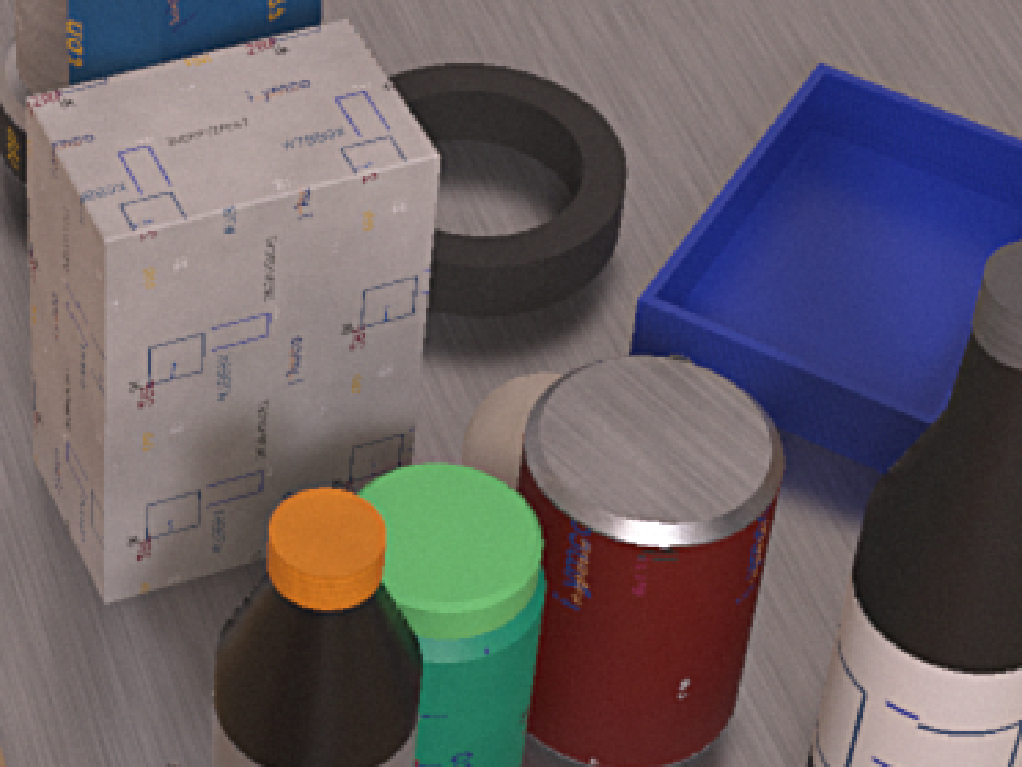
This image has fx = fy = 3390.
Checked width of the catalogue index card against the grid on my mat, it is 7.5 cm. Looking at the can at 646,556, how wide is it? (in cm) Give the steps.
Depth ≈ 96.8 cm
Opposite edges: (541, 545), (759, 588)
Span in pixels = sqrt((759 - 541)^2 + (588 - 545)^2) = 222 px
Actual span = depth * span in pixels / focal length = 96.8 * 222 / 3390 = 6.3 cm
